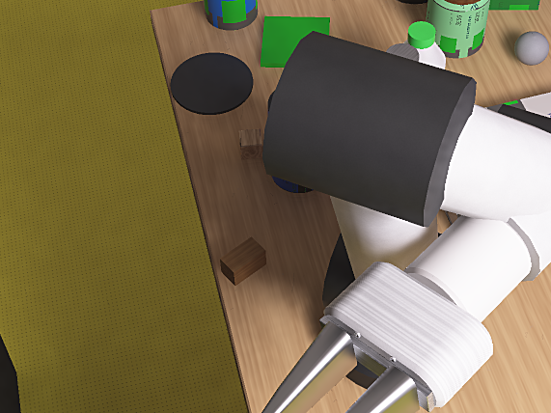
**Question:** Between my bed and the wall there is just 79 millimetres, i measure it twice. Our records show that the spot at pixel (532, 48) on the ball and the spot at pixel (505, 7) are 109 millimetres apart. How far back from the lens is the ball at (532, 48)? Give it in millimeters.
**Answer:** It's 1348 millimetres away.

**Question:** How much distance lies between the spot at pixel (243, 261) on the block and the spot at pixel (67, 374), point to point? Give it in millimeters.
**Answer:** Straight line: 994 millimetres.

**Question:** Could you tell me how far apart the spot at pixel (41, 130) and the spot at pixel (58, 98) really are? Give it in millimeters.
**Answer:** It comes to 97 millimetres.

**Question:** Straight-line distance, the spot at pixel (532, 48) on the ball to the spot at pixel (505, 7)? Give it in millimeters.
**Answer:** I get 109 millimetres.

